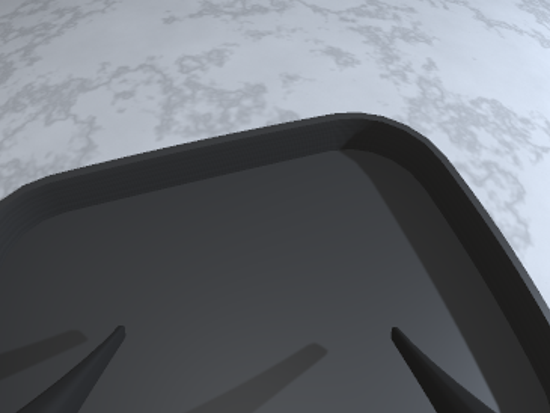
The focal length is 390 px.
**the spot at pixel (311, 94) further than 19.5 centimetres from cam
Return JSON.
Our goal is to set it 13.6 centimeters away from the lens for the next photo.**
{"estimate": true}

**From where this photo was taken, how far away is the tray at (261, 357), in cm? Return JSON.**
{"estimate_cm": 15.4}

